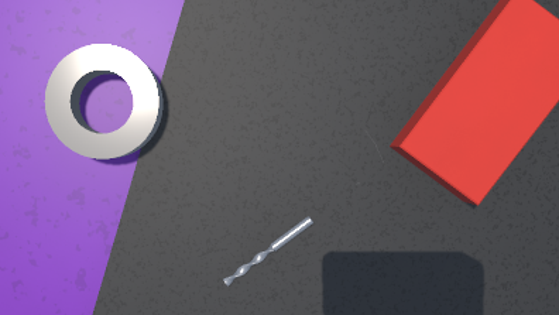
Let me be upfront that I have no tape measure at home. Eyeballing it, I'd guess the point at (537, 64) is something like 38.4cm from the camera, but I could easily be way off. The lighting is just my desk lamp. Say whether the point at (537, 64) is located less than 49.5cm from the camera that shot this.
yep
